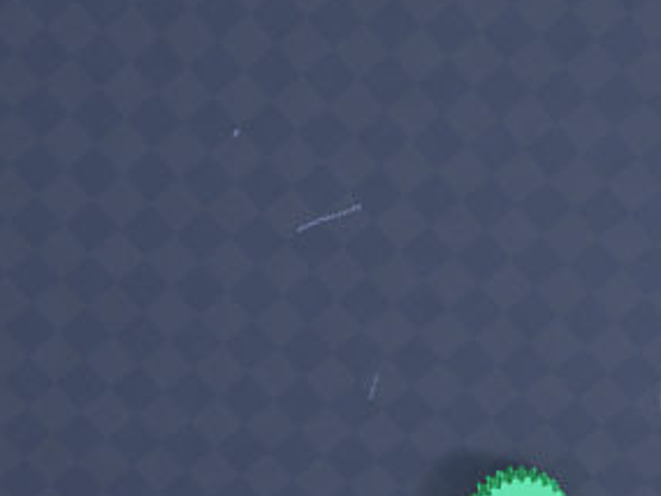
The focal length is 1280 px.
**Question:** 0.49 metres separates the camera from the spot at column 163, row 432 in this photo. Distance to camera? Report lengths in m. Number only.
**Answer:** 0.49

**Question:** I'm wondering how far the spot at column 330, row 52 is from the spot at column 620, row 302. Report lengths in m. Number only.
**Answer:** 0.14

